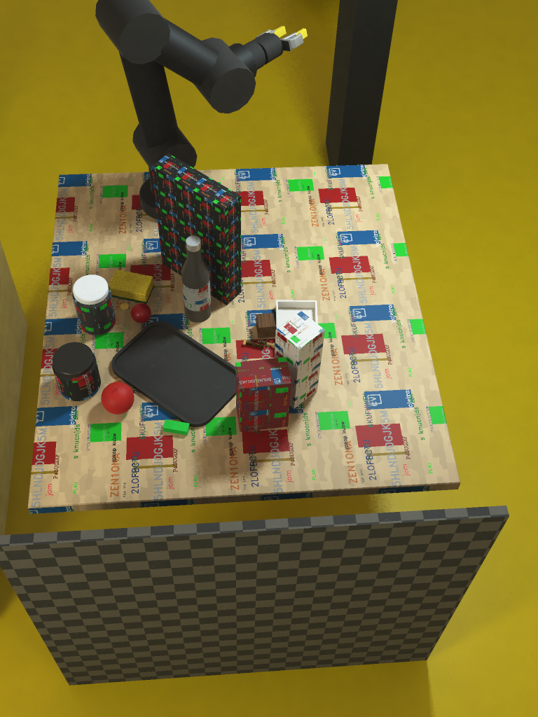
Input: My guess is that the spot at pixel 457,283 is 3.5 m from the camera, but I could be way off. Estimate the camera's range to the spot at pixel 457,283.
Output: 2.84 m
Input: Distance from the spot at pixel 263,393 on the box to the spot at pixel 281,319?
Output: 0.32 m
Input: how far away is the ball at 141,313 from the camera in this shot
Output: 1.9 m
